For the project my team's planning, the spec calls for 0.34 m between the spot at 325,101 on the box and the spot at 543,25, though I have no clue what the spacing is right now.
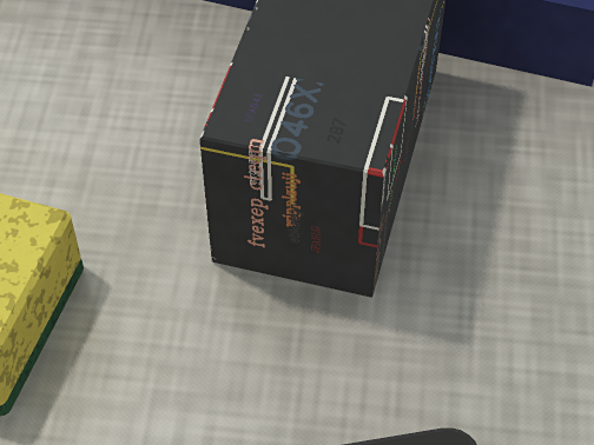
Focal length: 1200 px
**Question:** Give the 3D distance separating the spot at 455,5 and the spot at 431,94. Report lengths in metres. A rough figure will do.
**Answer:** 0.04

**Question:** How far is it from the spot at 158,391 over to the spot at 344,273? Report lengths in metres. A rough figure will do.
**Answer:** 0.08

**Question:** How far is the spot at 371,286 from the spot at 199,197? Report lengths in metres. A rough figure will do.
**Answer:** 0.08

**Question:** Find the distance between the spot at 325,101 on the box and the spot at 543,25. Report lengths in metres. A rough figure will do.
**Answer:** 0.13

